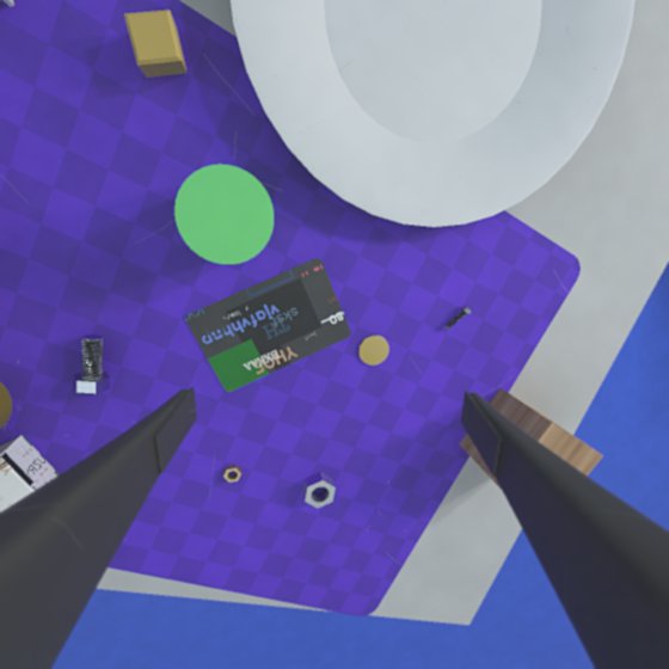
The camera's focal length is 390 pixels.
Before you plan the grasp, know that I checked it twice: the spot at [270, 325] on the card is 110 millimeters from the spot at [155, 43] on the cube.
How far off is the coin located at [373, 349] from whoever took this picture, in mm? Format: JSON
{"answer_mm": 194}
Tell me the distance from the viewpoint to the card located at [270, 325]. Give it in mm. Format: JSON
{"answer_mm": 181}
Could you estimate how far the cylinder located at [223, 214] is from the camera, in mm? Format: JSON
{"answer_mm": 130}
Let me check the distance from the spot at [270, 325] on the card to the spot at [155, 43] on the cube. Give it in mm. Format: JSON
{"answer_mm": 110}
